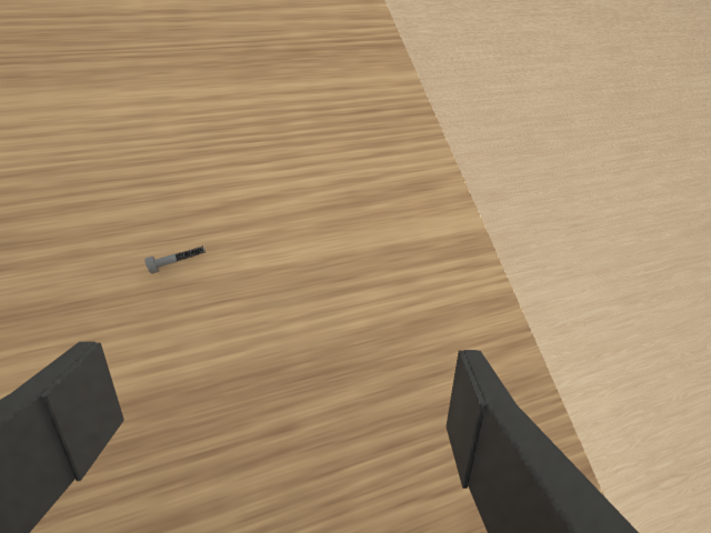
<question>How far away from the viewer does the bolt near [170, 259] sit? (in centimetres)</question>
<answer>25.2cm</answer>
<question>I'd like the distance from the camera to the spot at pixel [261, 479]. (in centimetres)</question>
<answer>21.9cm</answer>
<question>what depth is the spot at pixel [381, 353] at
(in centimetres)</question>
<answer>25.8cm</answer>
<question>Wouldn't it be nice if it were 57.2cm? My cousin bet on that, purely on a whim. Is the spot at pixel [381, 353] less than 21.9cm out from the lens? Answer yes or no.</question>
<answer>no</answer>
